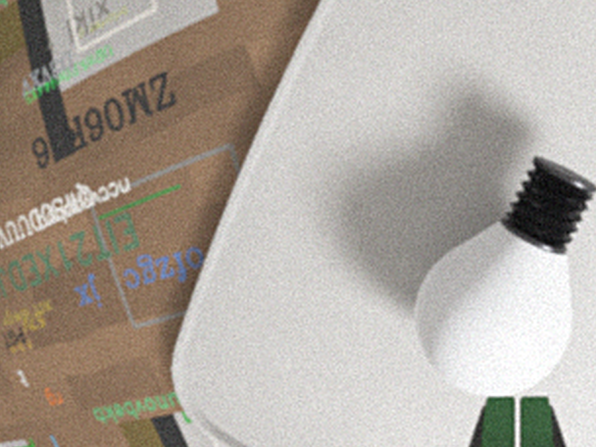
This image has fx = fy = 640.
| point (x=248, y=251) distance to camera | 11.3 inches |
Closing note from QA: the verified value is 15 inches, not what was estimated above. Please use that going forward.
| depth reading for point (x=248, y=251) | 15 inches |
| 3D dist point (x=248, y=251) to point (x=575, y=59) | 8.3 inches |
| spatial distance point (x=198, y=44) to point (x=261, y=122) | 2.5 inches |
